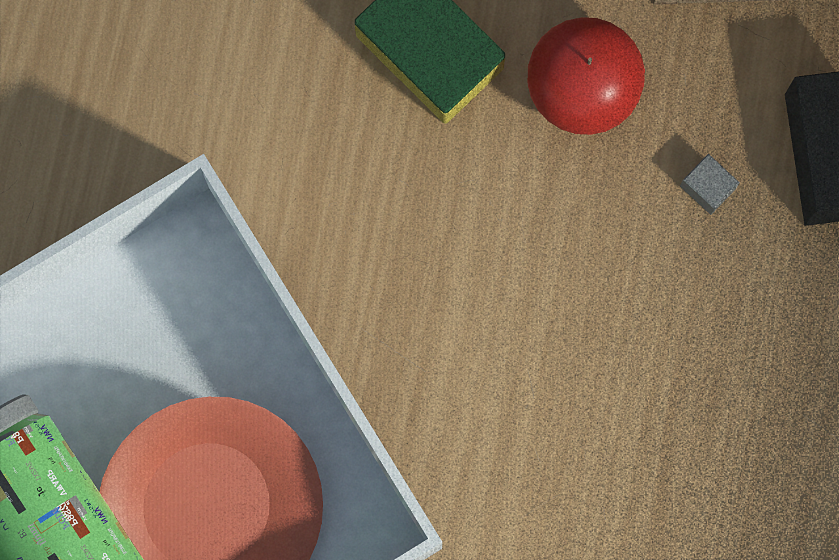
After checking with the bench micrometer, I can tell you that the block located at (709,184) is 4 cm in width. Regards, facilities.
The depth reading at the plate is 236 cm.
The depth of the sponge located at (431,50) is 241 cm.
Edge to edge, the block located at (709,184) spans 4 cm.
